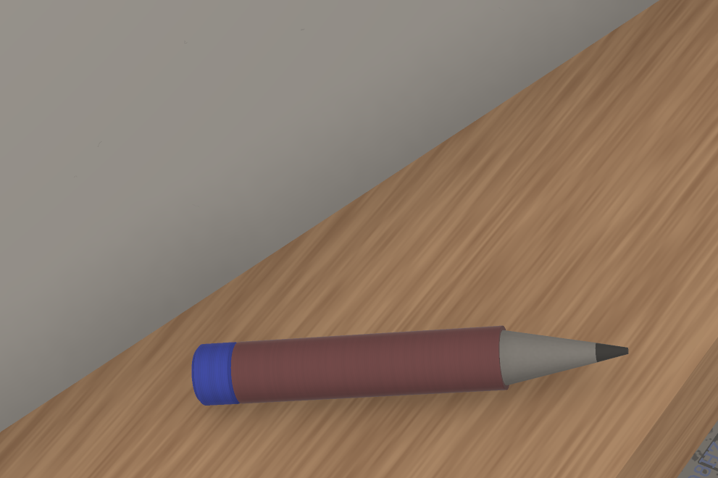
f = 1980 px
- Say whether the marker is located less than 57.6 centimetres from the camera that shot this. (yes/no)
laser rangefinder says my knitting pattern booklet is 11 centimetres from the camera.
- yes
